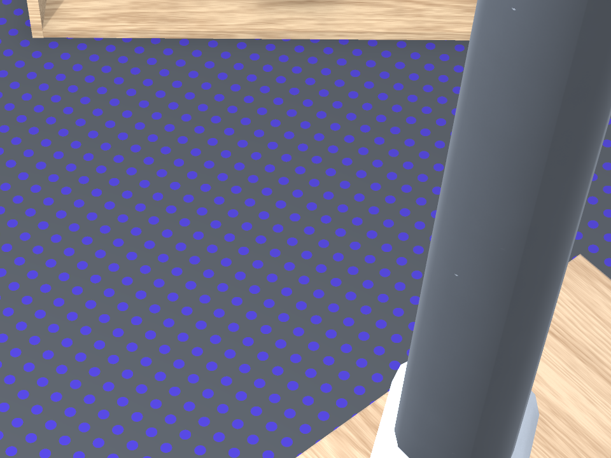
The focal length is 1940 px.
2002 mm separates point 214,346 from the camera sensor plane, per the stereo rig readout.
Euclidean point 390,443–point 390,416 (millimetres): 22
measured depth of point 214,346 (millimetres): 2002
